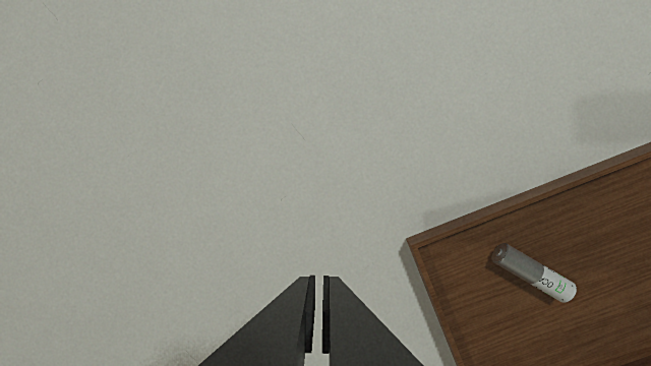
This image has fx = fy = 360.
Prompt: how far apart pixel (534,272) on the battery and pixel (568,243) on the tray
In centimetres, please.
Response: 3.5 cm.

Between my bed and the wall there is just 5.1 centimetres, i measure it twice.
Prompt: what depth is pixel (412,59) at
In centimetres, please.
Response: 22 cm.

